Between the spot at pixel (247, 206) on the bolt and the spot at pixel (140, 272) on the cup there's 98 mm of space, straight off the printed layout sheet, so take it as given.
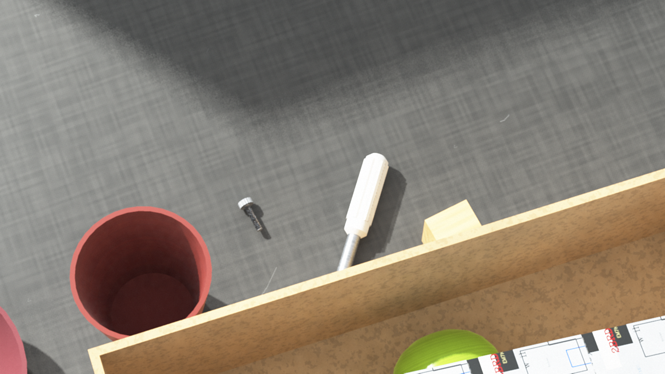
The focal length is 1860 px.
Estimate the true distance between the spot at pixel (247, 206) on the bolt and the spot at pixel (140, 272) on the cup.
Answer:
98 mm, as you mentioned.
